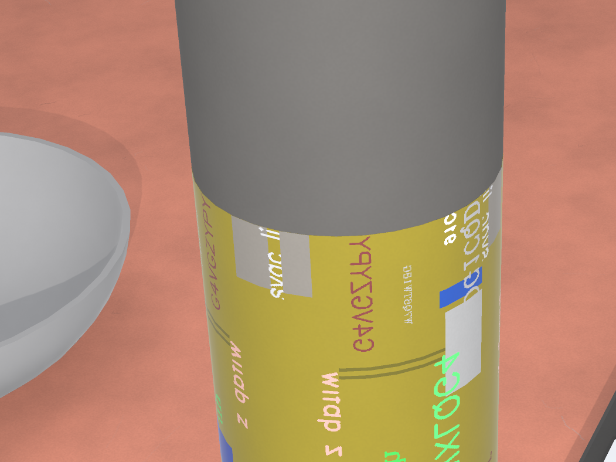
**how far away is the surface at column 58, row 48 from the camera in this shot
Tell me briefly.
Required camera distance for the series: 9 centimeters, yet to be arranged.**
About 88.2 centimeters.

